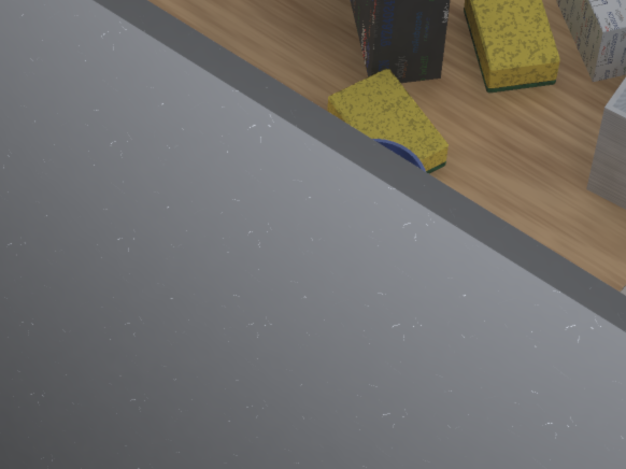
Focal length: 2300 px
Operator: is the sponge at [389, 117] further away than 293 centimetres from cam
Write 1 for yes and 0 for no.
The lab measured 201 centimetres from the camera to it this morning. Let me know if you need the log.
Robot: 0.
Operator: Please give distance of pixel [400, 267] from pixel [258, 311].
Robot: Approx. 19 centimetres.
